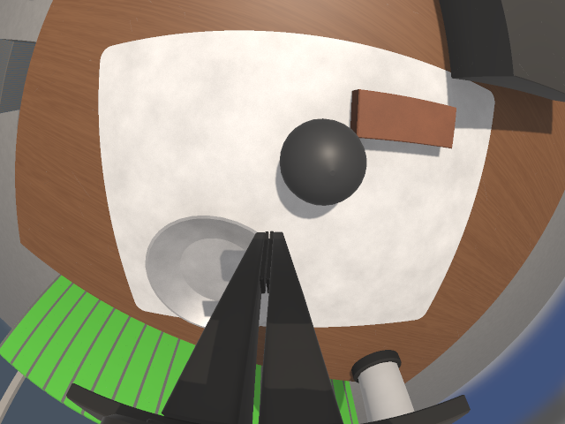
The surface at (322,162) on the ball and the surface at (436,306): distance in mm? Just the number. 317
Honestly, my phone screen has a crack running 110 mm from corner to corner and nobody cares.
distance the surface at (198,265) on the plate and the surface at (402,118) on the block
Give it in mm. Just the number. 249
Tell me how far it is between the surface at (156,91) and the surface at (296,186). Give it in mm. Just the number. 155
